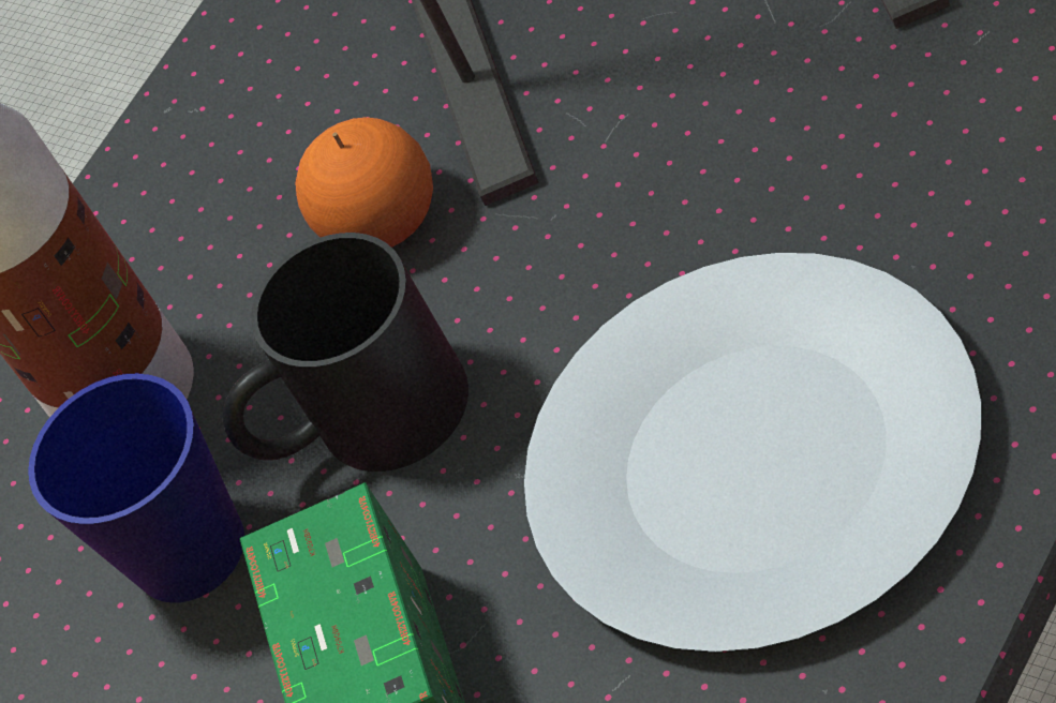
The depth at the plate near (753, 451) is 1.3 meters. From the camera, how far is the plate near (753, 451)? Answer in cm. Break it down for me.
Depth ≈ 130.0 cm (given)
No estimate is needed, so the answer is 130.0 cm.
